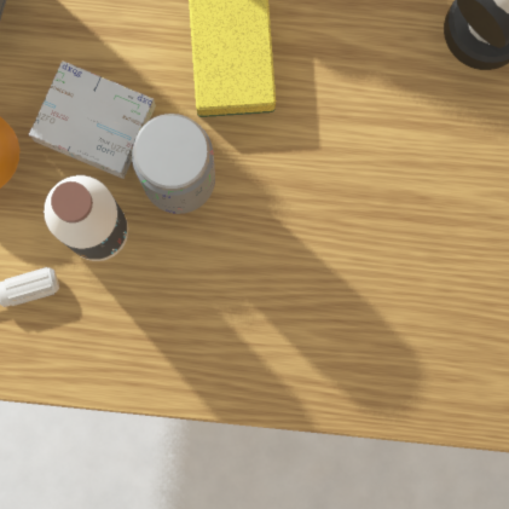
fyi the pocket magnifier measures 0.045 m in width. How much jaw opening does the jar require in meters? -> 0.06
